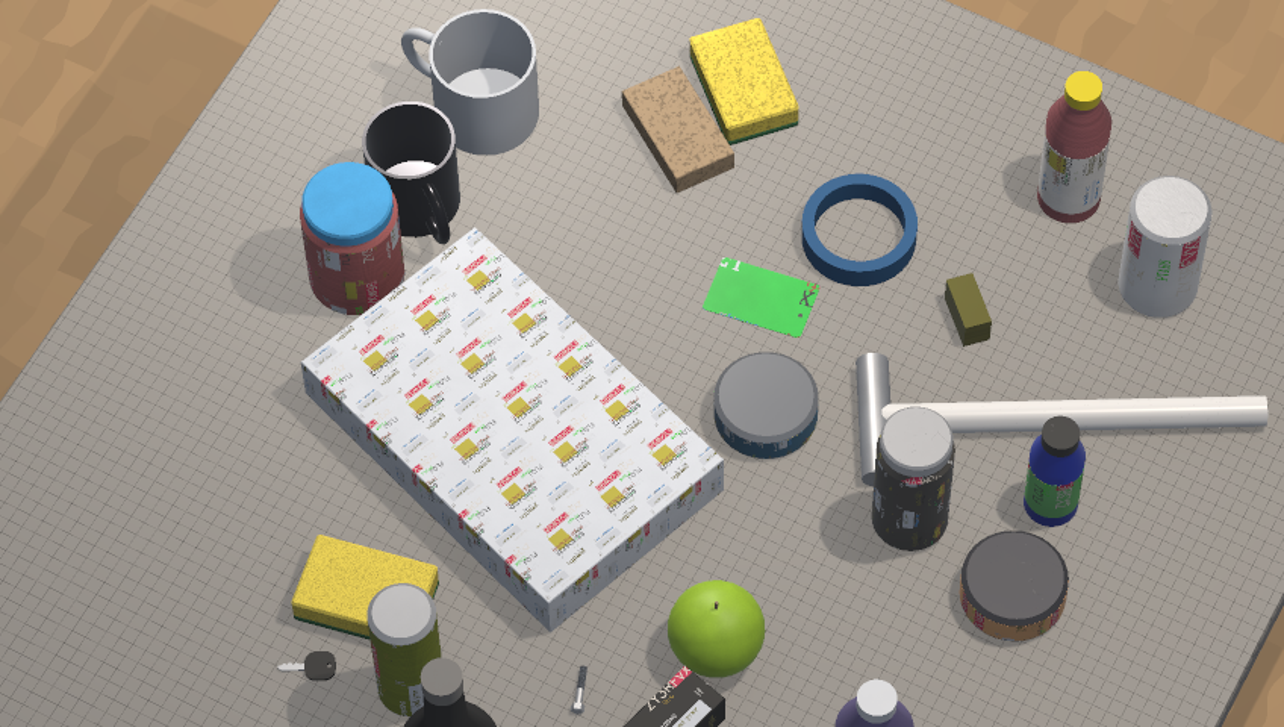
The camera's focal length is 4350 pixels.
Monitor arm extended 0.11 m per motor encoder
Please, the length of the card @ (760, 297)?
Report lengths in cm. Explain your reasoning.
Distance from the camera ~ 361.1 cm
Opposite edges: (711, 282), (808, 311)
Span in the image = sqrt((808 - 711)**2 + (311 - 282)**2) = 101 px
Actual span = distance from the camera * span in the image / focal length = 361.1 * 101 / 4350 = 8.4 cm
